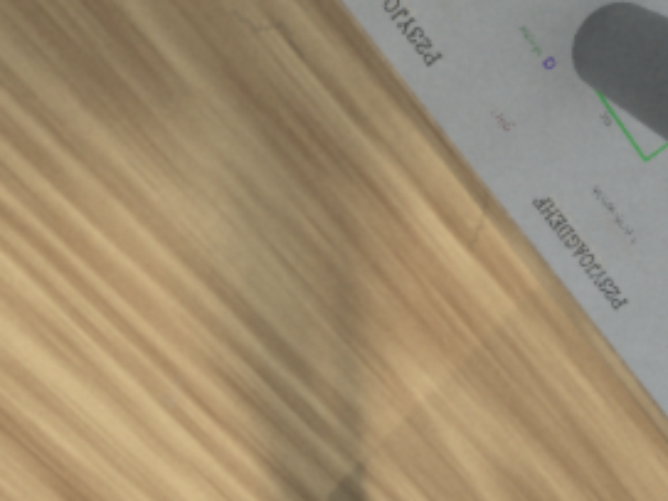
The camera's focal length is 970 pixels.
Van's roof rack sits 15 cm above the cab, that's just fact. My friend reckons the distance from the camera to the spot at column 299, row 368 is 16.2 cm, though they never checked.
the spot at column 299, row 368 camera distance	14.5 cm
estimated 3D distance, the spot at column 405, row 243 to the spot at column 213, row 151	3 cm
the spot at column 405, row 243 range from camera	13.8 cm
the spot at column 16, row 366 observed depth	14.1 cm
